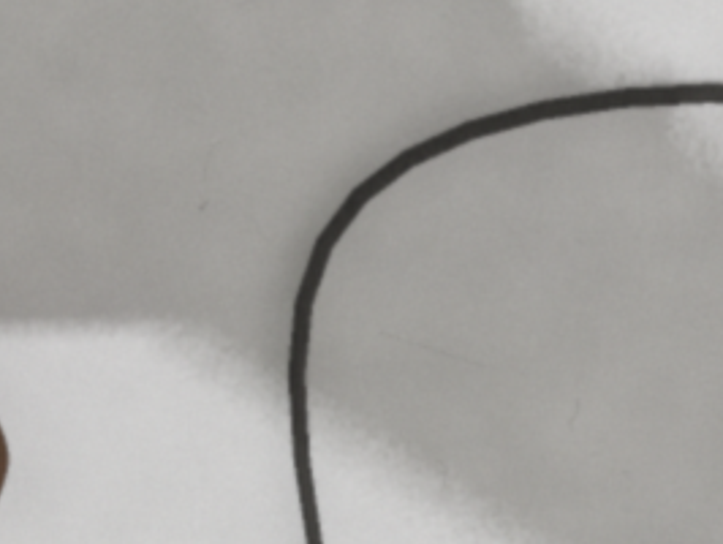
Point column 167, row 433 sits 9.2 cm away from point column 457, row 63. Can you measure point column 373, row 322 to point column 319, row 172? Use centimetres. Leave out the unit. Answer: 3.2
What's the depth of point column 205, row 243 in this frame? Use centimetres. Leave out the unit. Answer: 23.4
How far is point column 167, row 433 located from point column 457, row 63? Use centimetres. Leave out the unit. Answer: 9.2
